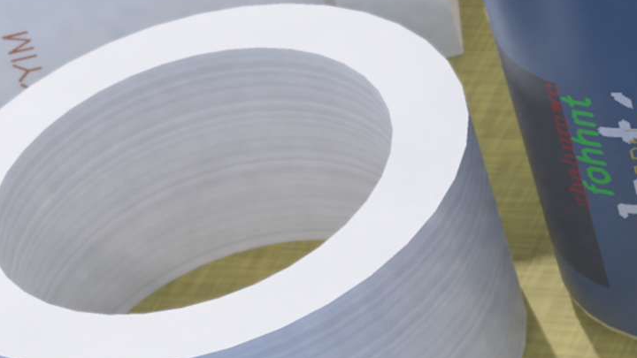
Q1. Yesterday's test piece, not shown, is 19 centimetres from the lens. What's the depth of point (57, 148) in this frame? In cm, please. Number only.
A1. 56.4

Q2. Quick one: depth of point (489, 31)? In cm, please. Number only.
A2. 63.3

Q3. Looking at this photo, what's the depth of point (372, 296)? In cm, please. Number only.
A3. 50.1

